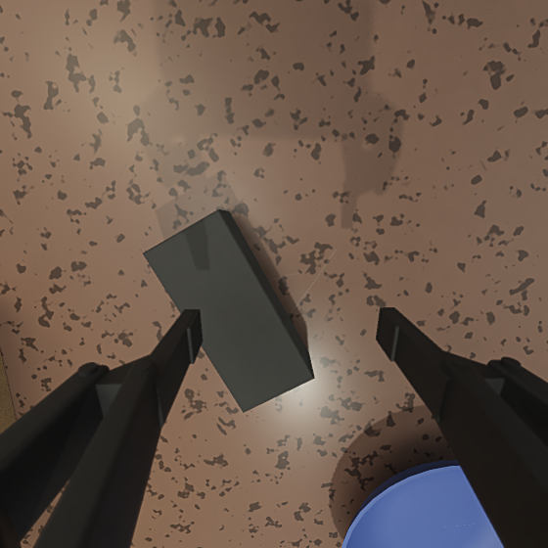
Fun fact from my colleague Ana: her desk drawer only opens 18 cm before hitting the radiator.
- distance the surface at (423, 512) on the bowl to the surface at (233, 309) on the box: 22.9 cm
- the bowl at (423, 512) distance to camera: 22.2 cm
